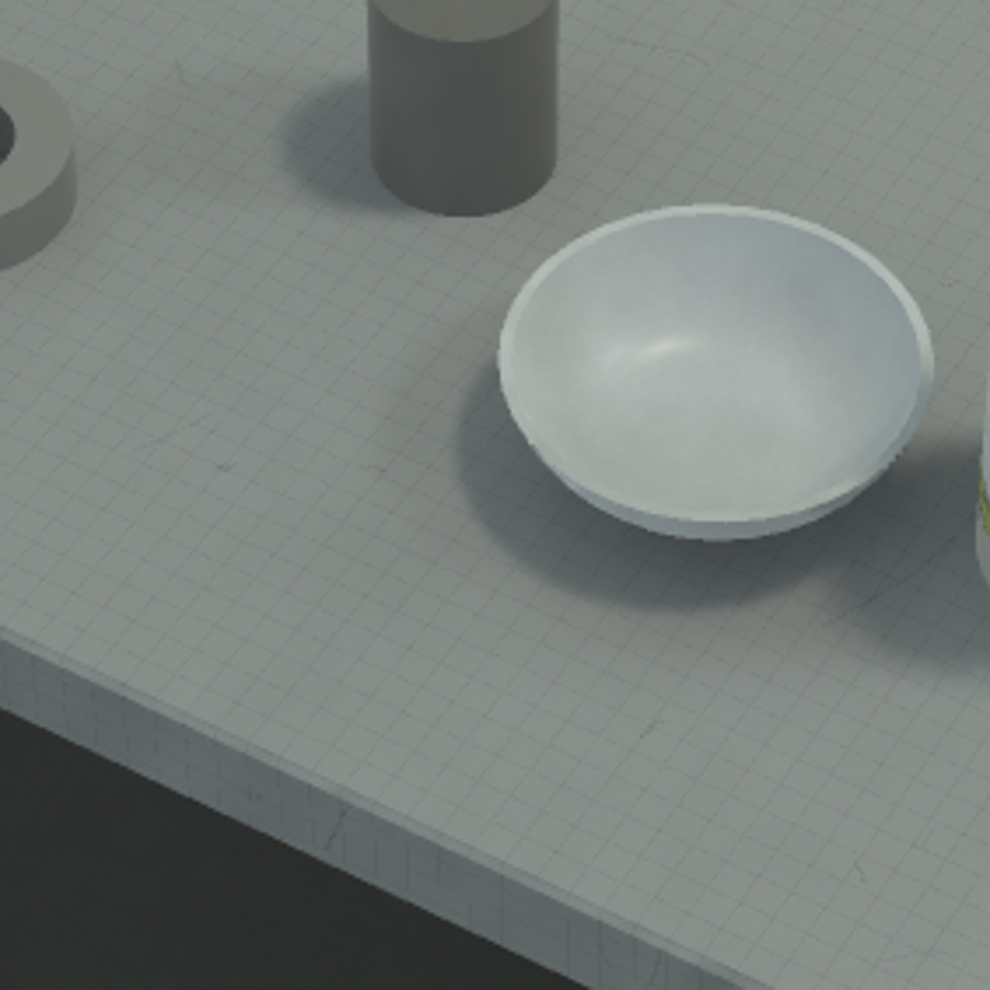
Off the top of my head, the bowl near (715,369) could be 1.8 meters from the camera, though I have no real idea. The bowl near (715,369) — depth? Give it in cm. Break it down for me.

Physical span ≈ 10.0 cm
Endpoints: (501, 370), (932, 370)
Span in the image = 932 − 501 = 431 px
Focal length ≈ 5620 px
Distance from the camera = focal length × physical span / span in the image = 5620 × 10.0 / 431 = 130.4 cm
